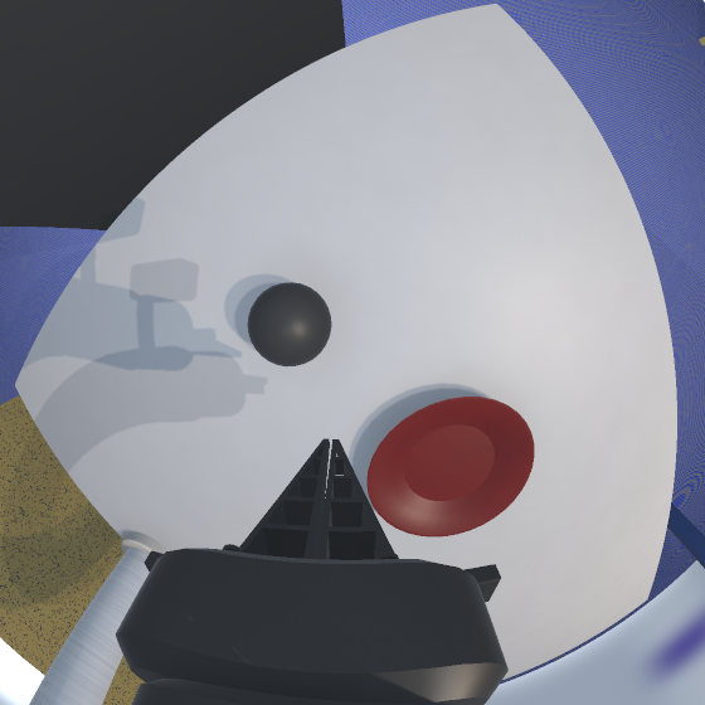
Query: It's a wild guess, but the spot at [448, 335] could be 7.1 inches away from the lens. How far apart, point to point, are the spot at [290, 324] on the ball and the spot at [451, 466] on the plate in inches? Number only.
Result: 7.4
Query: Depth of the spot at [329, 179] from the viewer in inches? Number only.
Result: 8.1
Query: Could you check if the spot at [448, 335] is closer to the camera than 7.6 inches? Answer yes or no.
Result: No.
